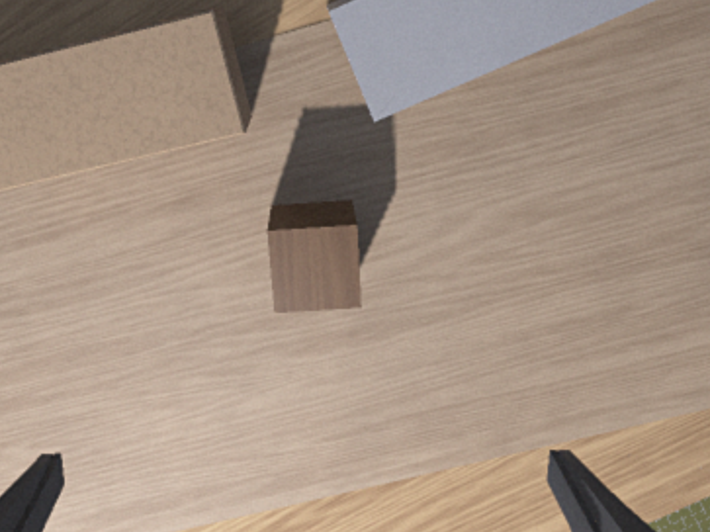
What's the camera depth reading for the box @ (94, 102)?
27.5 centimeters
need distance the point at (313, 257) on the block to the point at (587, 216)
11.9 centimeters
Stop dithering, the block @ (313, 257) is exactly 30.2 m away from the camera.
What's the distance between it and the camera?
That 30.2 m doesn't fit this picture. I'd estimate 30.2 centimeters.
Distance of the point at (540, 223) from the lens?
33.8 centimeters
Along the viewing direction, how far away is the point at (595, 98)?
32.1 centimeters
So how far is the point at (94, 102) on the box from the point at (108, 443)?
16.8 centimeters
